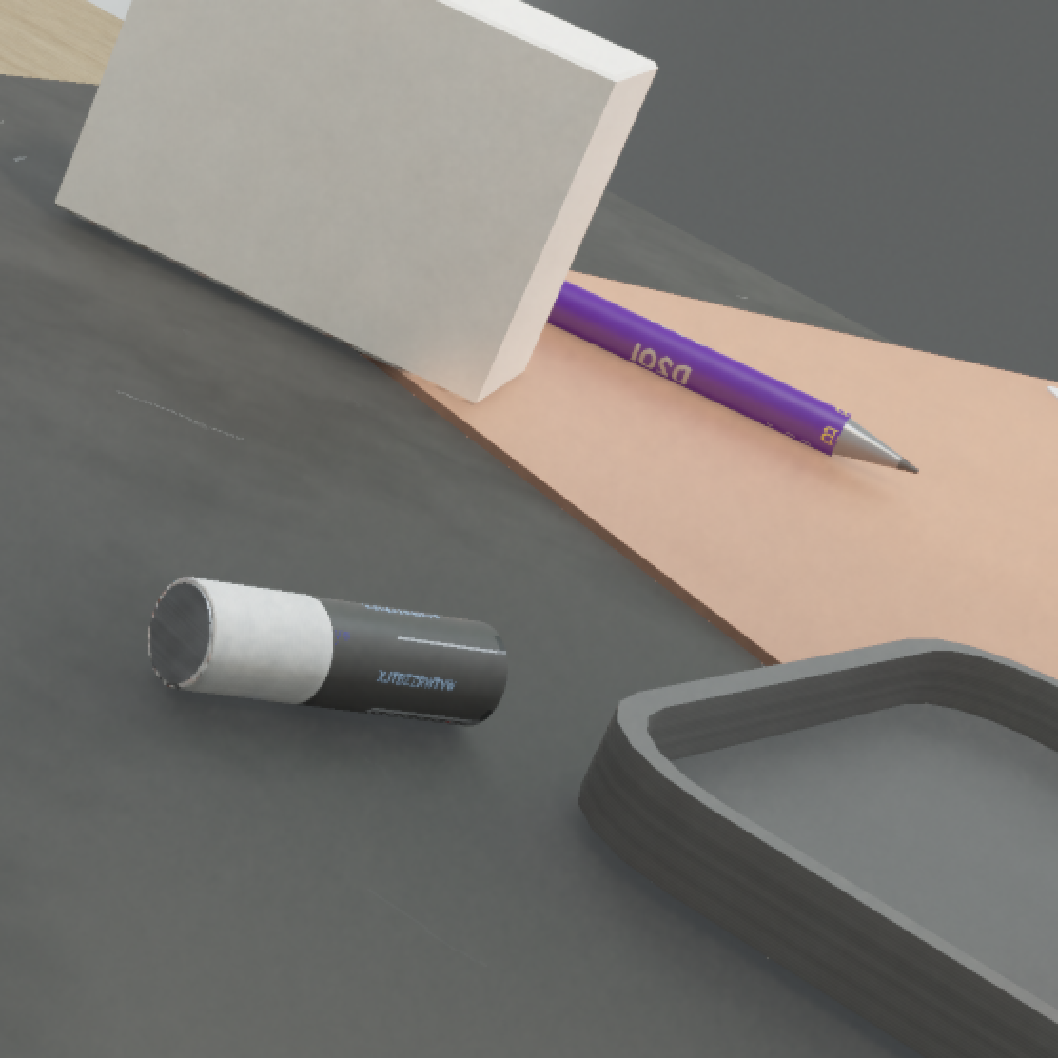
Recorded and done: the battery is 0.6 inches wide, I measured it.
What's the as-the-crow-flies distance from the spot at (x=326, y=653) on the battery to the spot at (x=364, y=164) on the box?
roughly 8.5 inches

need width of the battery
0.6 inches

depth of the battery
roughly 18.5 inches

